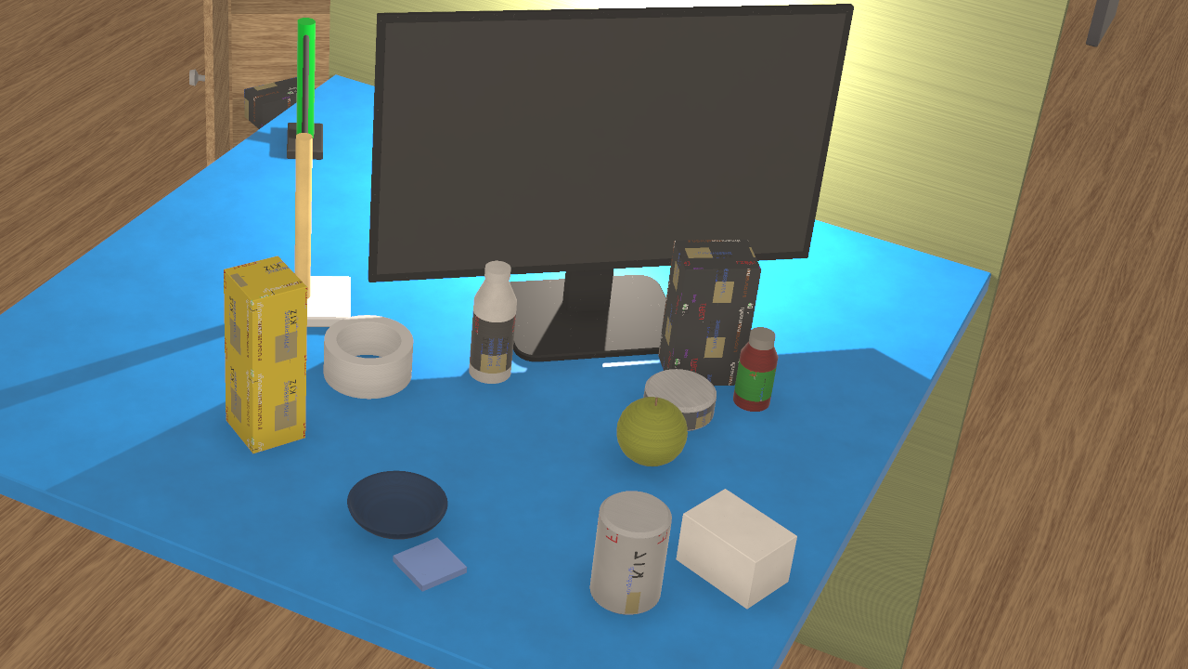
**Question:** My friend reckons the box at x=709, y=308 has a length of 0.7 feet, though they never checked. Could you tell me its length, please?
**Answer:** 0.5 feet.

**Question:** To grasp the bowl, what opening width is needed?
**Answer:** 0.3 feet.

